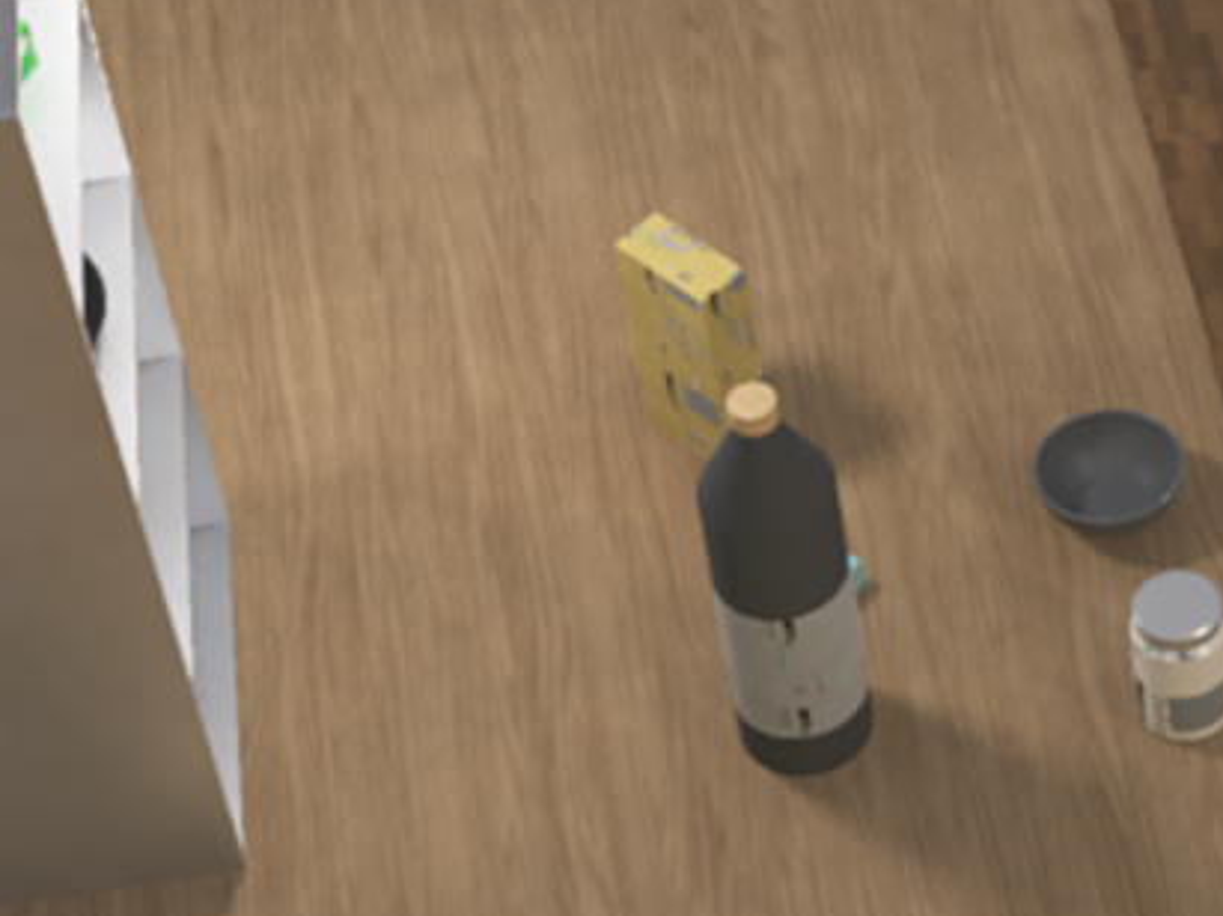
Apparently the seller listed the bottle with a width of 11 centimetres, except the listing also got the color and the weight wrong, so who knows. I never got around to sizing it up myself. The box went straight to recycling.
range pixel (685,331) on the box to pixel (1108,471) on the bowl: 30 centimetres
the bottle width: 9 centimetres
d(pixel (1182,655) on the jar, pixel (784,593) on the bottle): 26 centimetres
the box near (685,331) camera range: 349 centimetres
